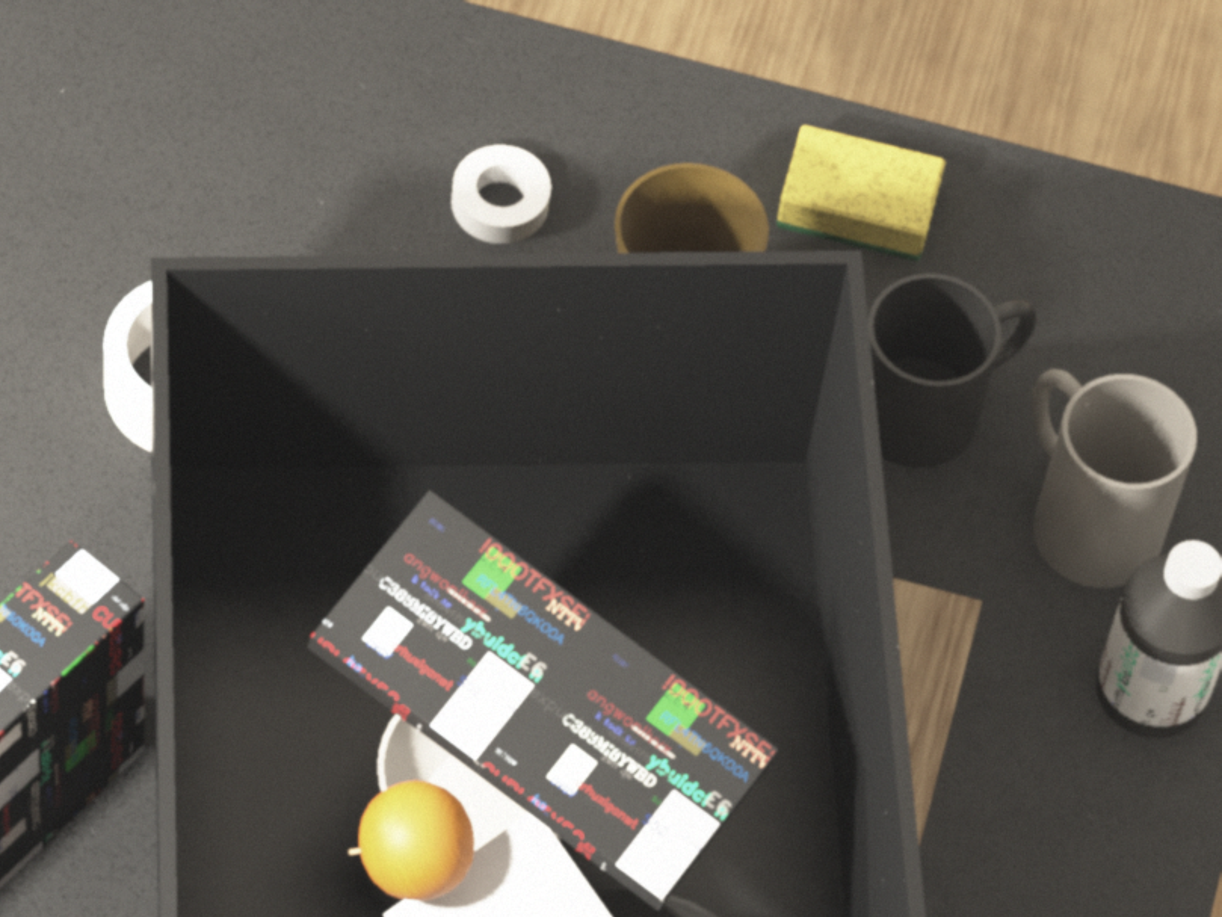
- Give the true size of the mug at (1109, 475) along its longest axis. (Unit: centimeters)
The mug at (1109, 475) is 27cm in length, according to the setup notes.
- 27cm
